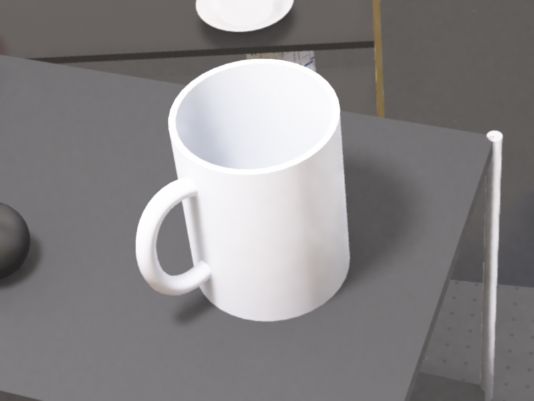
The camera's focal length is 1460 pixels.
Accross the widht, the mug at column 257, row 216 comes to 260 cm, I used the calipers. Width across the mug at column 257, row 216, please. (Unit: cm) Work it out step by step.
260 cm can't be right, so I'll go by the picture.
Depth ≈ 73.3 cm
Opposite edges: (175, 165), (346, 212)
Size in the image = √((346 − 175)² + (212 − 165)²) = 177 px
True size = depth × size in the image ÷ focal length = 73.3 × 177 ÷ 1460 = 8.9 cm
